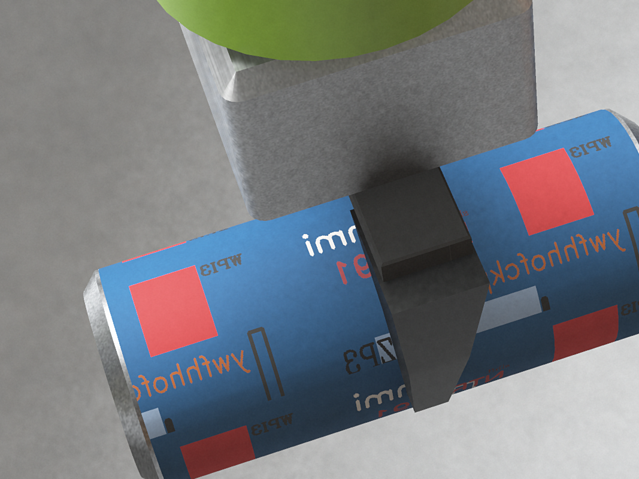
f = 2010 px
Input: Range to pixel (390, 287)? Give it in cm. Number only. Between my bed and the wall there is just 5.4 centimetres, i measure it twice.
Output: 38.3
